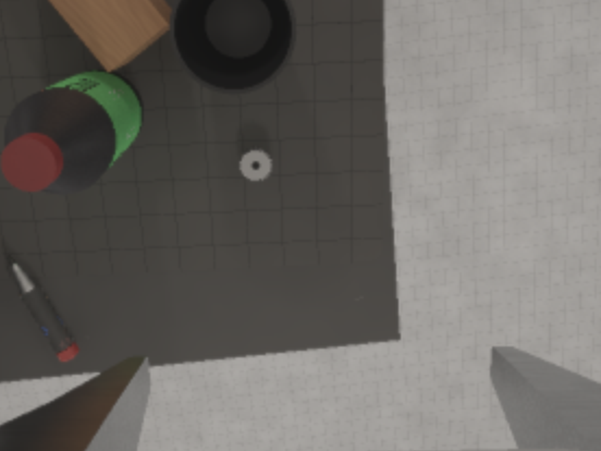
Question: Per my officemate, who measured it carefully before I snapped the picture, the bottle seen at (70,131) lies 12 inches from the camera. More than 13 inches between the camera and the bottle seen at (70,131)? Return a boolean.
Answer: false

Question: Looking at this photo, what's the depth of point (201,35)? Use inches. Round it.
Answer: 15

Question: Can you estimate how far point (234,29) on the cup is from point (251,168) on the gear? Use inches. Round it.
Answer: 4

